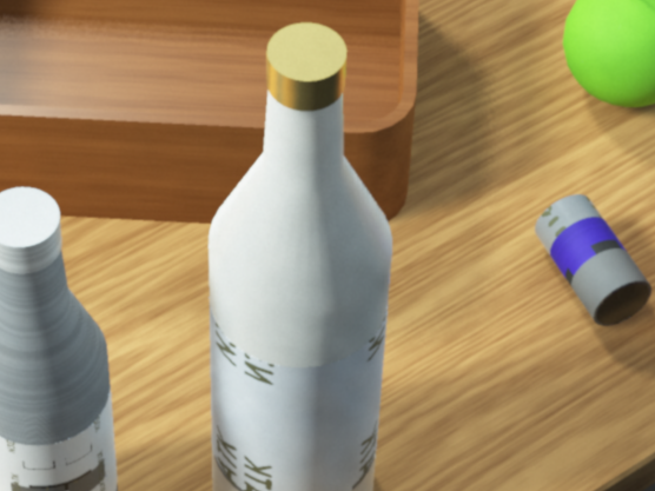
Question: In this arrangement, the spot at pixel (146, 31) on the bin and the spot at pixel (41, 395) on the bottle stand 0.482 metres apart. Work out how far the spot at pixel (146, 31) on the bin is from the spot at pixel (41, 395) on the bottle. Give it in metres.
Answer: 0.482 m.

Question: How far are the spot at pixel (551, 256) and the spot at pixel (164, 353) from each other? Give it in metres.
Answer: 0.26 m.

